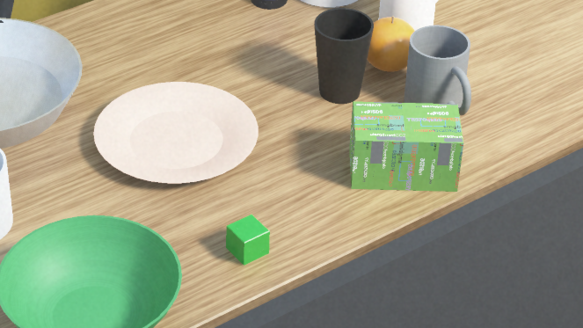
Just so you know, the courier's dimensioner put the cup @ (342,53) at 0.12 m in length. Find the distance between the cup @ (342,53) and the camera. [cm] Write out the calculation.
True size = 12.0 cm (from the question)
Opposite edges: (343, 8), (343, 103)
Size in pixels = 103 - 8 = 95 px
Focal length: about 1430 px
Distance from the camera = focal length * true size / size in pixels = 1430 * 12.0 / 95 = 180.6 cm
